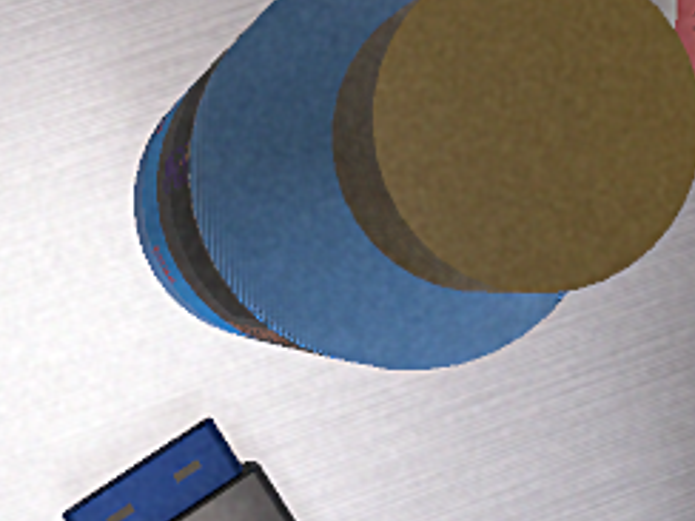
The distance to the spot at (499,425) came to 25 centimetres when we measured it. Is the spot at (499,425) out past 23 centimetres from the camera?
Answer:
yes
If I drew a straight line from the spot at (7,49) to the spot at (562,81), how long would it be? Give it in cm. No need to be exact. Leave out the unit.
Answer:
13
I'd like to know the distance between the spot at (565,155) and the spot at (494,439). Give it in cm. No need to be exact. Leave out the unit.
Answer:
14
